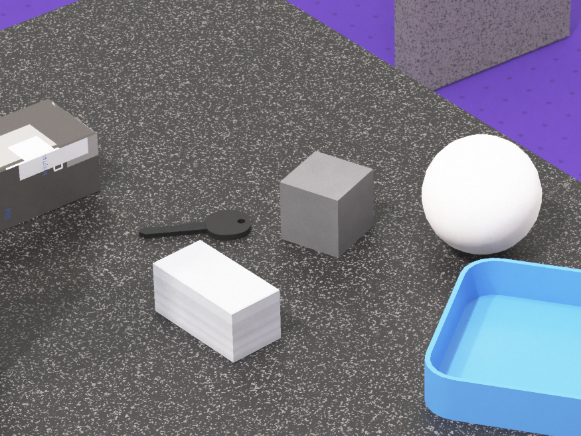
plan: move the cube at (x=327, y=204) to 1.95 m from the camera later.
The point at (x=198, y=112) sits 1.63 m from the camera.
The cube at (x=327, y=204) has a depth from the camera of 1.5 m.
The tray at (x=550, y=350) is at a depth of 1.44 m.
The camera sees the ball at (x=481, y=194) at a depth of 1.48 m.
